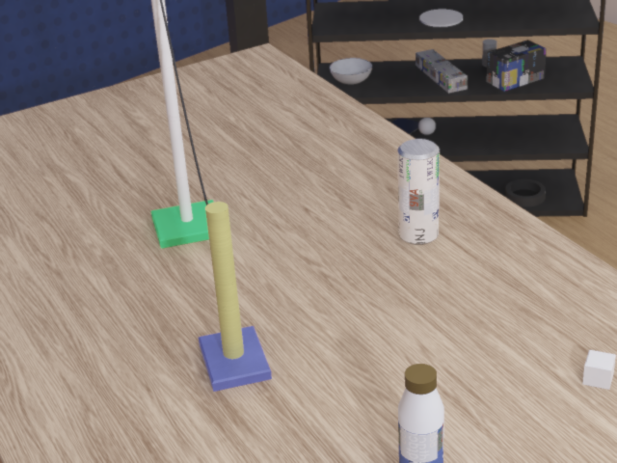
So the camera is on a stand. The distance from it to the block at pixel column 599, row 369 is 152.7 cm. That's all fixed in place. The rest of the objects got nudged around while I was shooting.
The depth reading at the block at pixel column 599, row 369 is 152.7 cm.
